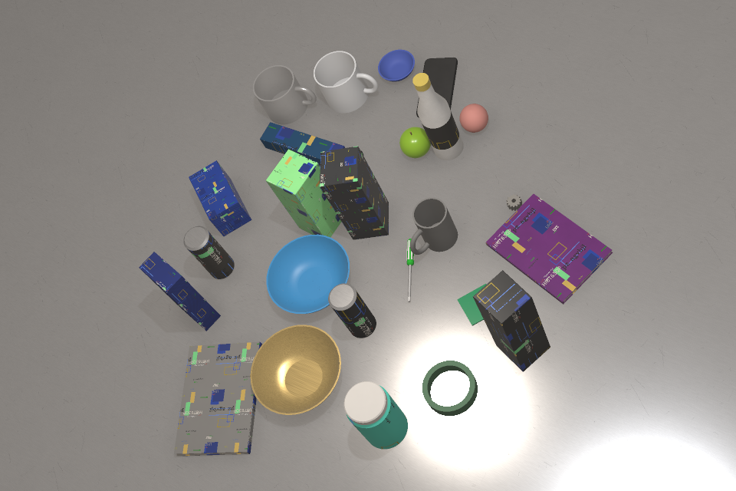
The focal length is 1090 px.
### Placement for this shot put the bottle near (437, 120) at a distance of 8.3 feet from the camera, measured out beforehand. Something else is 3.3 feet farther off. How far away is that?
11.6 feet

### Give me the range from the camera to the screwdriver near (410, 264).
around 8.4 feet

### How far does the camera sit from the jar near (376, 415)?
around 7.3 feet

